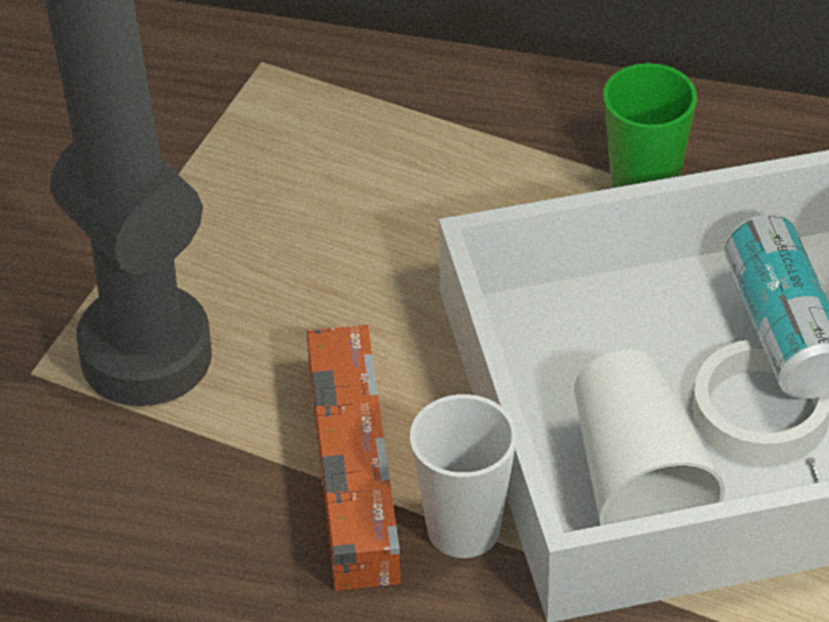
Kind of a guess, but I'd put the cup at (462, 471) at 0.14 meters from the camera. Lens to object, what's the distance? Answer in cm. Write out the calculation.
Physical span ≈ 11.0 cm
Opposite edges: (463, 394), (463, 557)
Span in pixels = 557 - 394 = 163 px
Focal length ≈ 2920 px
Depth = focal length × physical span / span in pixels = 2920 × 11.0 / 163 = 197.1 cm
